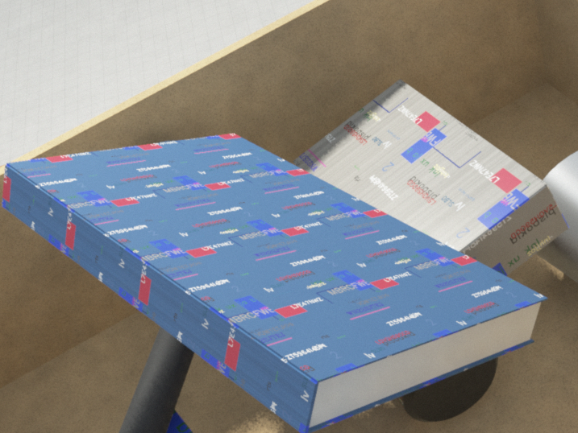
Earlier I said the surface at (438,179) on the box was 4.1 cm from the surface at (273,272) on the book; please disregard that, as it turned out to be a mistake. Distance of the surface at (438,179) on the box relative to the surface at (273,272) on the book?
roughly 17.2 cm
